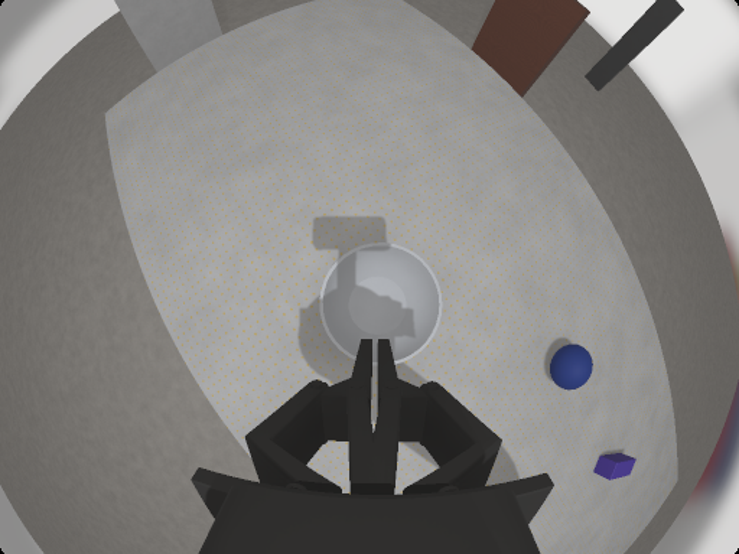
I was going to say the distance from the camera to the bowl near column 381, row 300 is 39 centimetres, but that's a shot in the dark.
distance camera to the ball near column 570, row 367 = 25.4 centimetres
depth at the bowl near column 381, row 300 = 28.8 centimetres
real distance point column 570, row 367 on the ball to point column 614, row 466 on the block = 23.9 centimetres
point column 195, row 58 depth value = 32.1 centimetres
